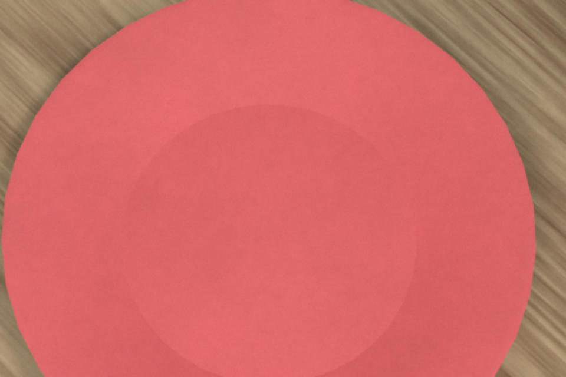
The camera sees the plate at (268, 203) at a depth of 576 mm.
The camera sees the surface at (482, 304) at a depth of 550 mm.
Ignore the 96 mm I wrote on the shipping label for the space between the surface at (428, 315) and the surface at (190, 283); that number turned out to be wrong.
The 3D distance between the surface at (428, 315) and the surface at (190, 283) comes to 95 mm.
